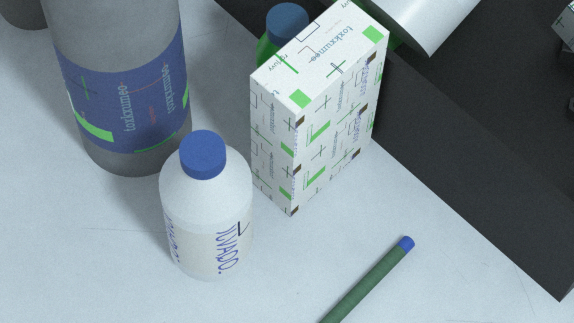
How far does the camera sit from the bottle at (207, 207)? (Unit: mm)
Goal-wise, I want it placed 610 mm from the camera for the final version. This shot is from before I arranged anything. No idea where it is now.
743 millimetres from the camera.
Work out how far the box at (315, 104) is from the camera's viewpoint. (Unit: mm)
Close to 741 millimetres.
